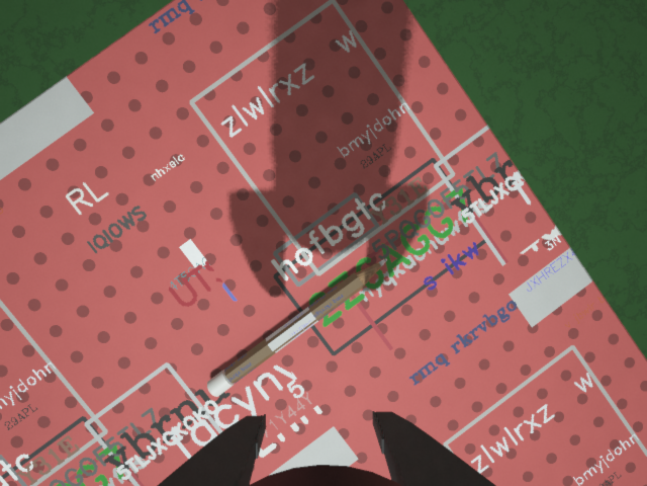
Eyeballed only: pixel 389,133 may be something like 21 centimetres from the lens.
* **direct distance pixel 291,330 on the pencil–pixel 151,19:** 20.1 centimetres.
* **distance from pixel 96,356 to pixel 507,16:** 121 centimetres.
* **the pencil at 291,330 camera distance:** 22.2 centimetres.
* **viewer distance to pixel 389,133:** 23.1 centimetres.
